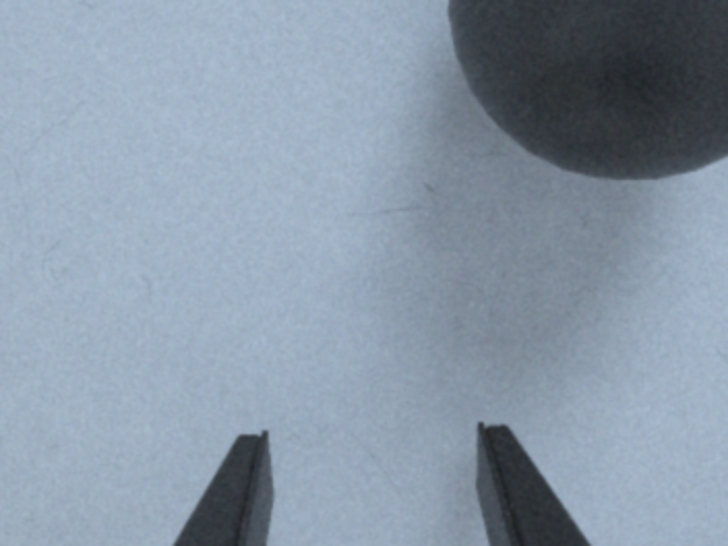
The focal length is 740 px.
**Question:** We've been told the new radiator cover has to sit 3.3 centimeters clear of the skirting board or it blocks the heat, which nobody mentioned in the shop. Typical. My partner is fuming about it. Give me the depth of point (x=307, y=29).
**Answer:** ~10.4 centimeters

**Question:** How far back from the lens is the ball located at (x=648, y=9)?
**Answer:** ~6.4 centimeters

